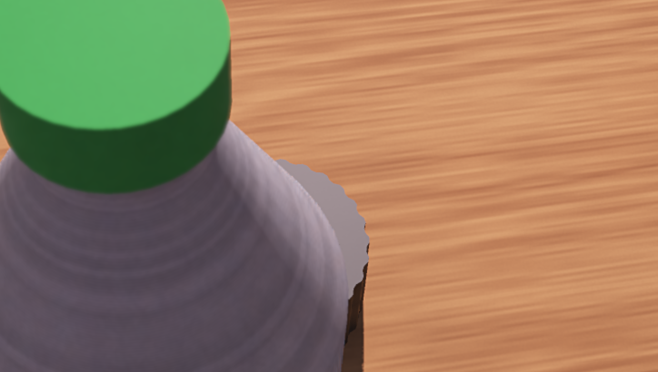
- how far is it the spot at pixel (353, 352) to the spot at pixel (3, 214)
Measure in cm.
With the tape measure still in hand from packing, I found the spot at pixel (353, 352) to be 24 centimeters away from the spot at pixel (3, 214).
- 24 centimeters
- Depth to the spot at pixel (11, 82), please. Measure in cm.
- 19 centimeters
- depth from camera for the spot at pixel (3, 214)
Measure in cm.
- 22 centimeters
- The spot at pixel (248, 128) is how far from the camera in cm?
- 50 centimeters
